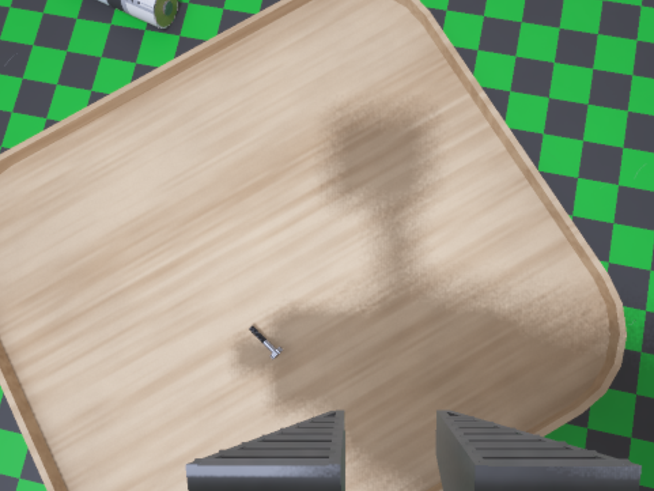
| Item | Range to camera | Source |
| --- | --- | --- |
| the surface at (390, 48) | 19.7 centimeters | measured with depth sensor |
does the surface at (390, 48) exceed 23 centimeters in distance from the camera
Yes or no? No.
